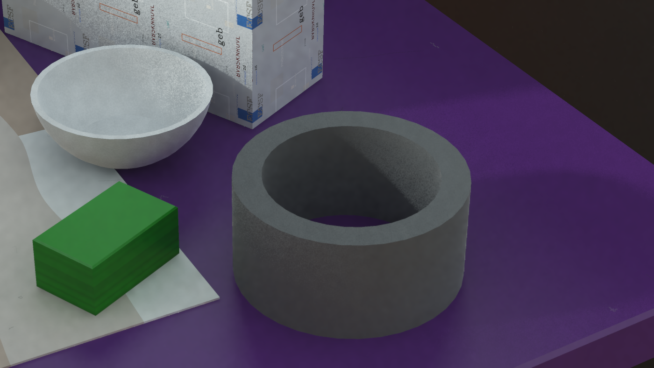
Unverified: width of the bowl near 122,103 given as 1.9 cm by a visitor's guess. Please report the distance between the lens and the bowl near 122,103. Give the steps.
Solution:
Actual size ≈ 8.1 cm
Opposite edges: (33, 106), (208, 106)
Size in pixels = 208 − 33 = 175 px
Focal length ≈ 1740 px
Depth = focal length × actual size / size in pixels = 1740 × 8.1 / 175 = 80.5 cm
